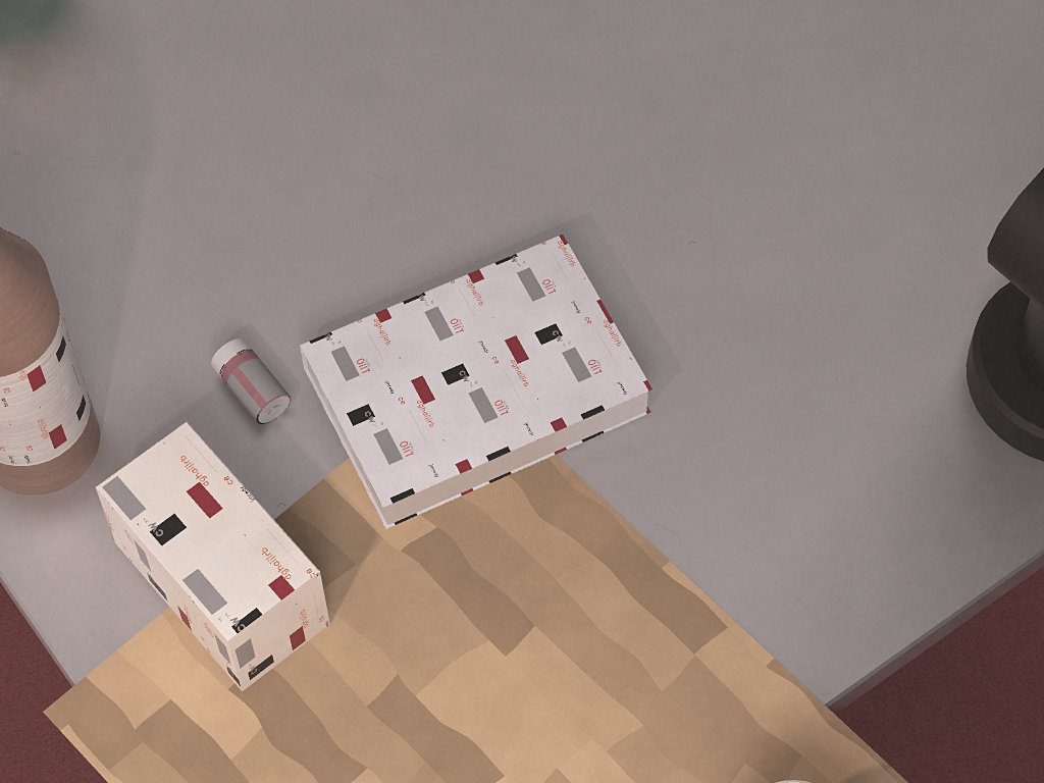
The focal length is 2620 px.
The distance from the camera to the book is 1.6 meters.
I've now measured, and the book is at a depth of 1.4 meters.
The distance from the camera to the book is 1.4 meters.
